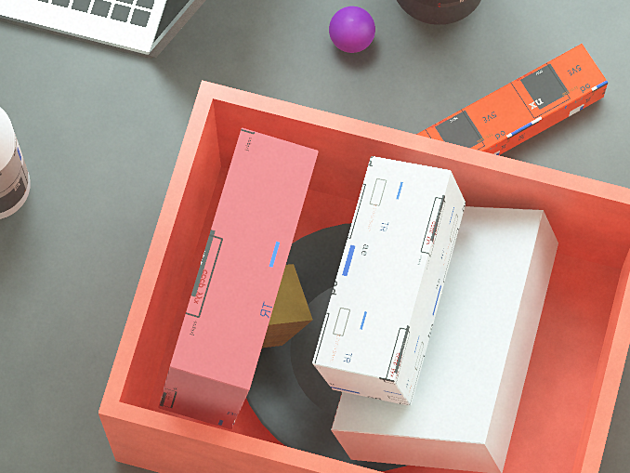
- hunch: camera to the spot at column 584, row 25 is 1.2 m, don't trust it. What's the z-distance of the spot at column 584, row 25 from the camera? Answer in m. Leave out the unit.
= 2.21
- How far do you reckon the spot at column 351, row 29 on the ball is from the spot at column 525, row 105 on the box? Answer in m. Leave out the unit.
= 0.17
